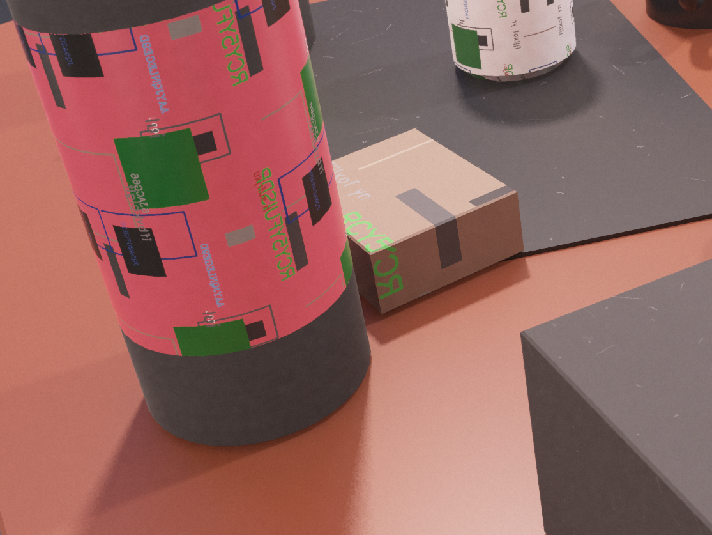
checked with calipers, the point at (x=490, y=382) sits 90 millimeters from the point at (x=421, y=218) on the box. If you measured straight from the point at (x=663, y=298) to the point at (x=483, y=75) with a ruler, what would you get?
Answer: I get 385 millimeters.
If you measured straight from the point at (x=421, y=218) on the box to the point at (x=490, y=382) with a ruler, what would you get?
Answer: It's 90 millimeters, as stated.
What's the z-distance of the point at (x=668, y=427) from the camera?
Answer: It's 305 millimeters away.
